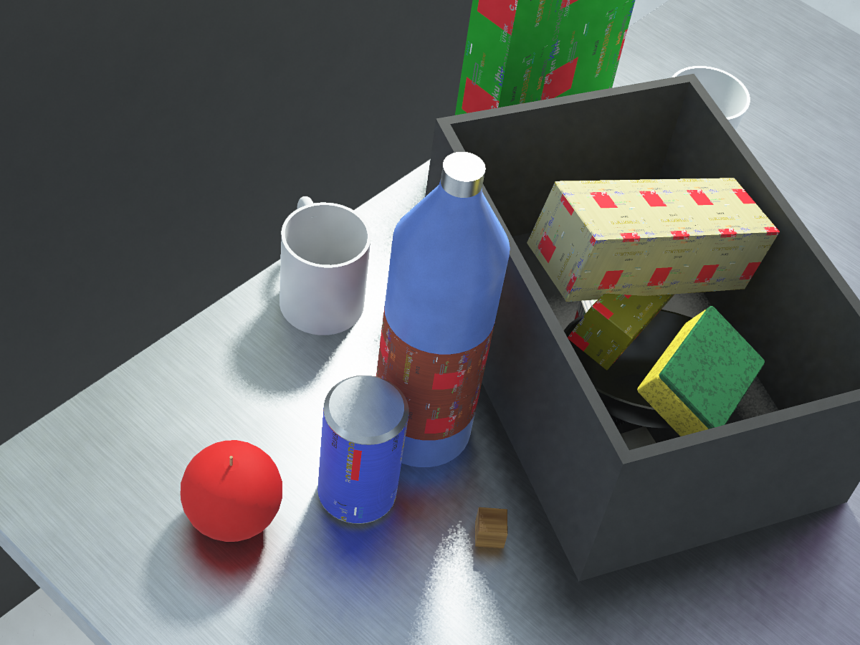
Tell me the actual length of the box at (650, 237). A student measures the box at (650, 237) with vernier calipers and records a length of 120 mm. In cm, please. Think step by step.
True size ≈ 12.0 cm (as stated)
So the length is 12.0 cm.
